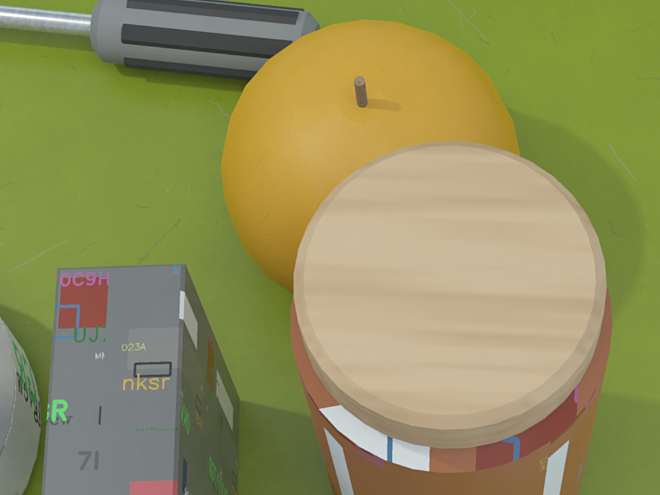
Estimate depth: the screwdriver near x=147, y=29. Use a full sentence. The camera is separated from the screwdriver near x=147, y=29 by 44.9 cm.
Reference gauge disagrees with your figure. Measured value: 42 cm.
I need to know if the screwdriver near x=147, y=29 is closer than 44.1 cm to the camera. yes
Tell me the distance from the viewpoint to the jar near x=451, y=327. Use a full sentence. Relative to the camera, the jar near x=451, y=327 sits at a depth of 26.8 cm.
